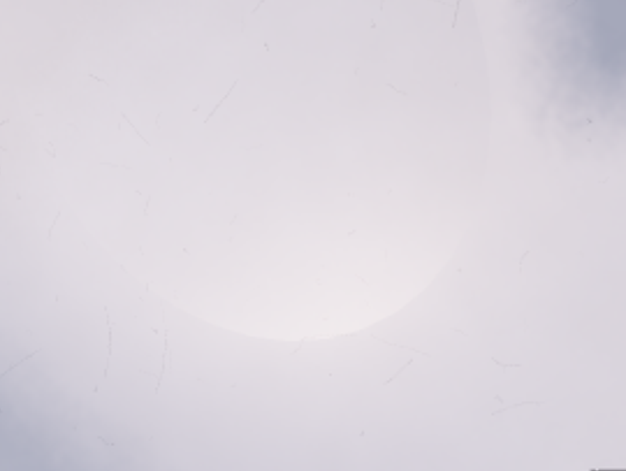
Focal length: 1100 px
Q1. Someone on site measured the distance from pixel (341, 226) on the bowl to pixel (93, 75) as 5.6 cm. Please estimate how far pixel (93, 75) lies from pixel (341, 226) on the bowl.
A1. I'll go with the given 5.6 cm.

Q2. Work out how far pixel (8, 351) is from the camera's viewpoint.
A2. 24.3 cm.

